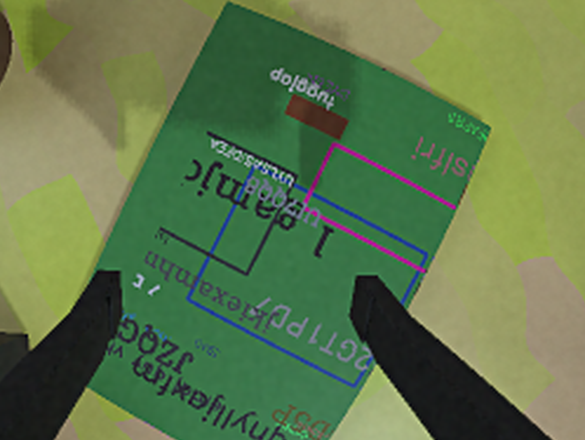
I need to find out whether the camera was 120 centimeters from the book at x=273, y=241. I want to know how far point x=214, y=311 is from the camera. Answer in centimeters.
Approx. 20.7 centimeters
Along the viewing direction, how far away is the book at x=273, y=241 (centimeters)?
Approx. 20.7 centimeters
